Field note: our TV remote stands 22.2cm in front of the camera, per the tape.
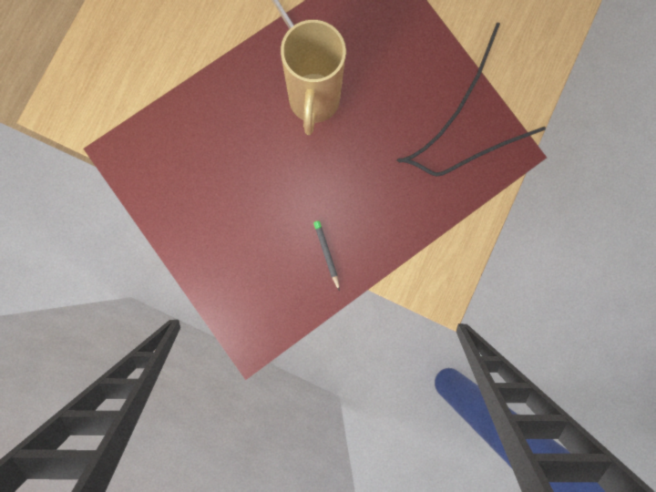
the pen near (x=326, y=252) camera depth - 48.9cm
